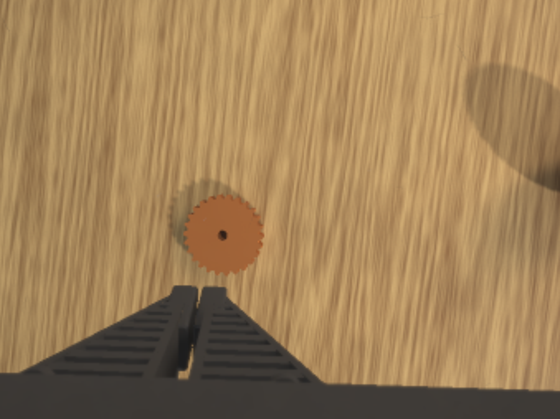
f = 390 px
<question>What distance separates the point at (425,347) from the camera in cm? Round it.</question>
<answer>22 centimeters</answer>
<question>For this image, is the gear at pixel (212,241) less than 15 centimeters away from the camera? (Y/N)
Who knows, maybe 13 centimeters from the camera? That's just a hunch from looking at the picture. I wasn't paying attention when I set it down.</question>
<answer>N</answer>
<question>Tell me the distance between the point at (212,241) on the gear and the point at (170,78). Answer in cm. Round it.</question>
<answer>9 centimeters</answer>
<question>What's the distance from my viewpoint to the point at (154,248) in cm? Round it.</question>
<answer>22 centimeters</answer>
